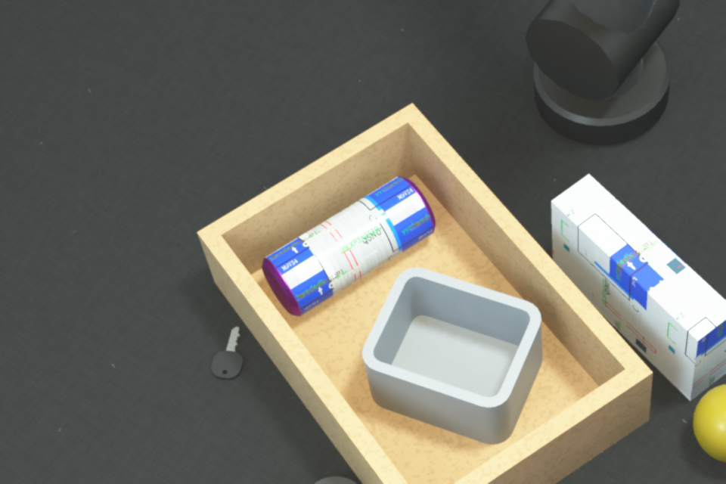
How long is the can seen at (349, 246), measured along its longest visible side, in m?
I'd say 0.139 m.
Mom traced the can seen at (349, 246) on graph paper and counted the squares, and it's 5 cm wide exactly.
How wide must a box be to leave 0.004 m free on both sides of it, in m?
It works out to 0.058 m.
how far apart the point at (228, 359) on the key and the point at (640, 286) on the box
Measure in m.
I get 0.316 m.
